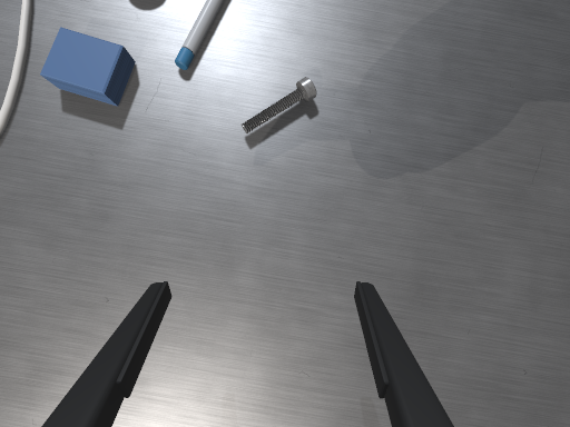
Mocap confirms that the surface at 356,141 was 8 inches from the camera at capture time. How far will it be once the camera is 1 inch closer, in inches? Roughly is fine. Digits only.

7

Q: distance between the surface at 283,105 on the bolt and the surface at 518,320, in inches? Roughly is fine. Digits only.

8

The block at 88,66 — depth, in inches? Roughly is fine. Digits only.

7

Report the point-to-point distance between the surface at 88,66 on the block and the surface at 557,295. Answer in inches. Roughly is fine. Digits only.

13

